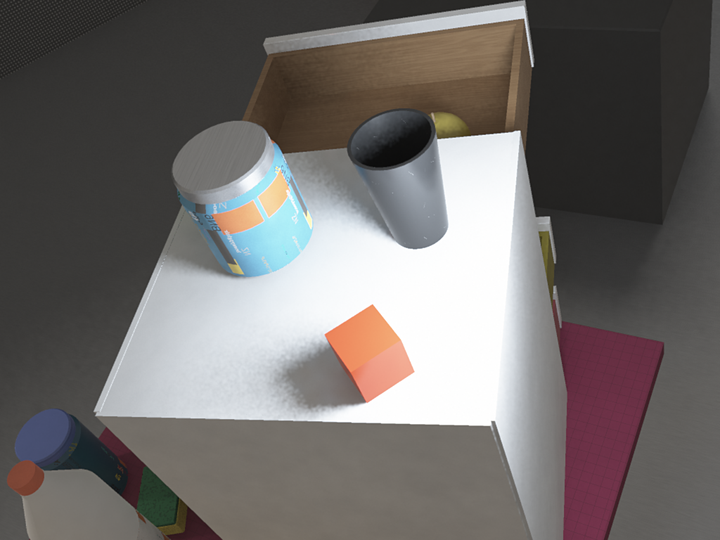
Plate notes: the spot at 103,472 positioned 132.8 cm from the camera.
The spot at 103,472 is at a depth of 132.8 cm.
